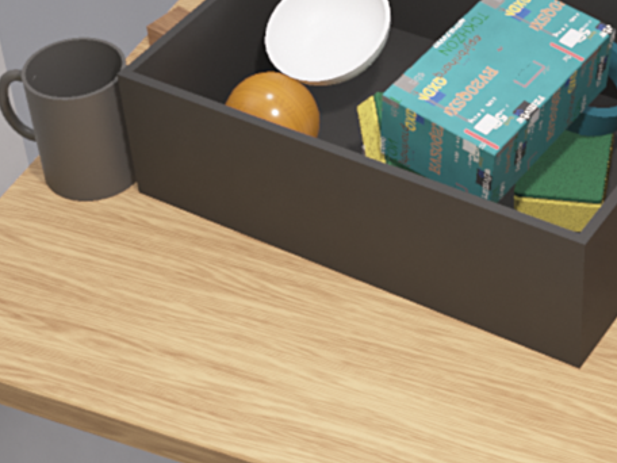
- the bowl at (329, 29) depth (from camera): 1.43m
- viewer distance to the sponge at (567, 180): 1.32m
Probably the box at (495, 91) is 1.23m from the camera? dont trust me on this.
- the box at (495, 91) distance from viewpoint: 1.25m
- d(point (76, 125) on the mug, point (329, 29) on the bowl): 0.23m
